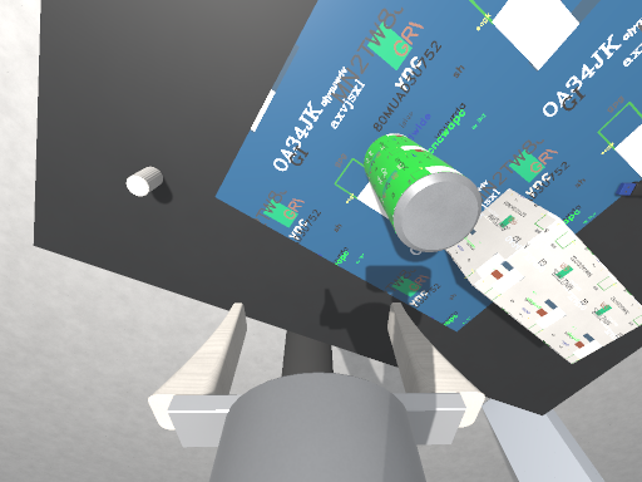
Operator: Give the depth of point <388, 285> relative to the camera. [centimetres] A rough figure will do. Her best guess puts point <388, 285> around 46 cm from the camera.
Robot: 37 cm
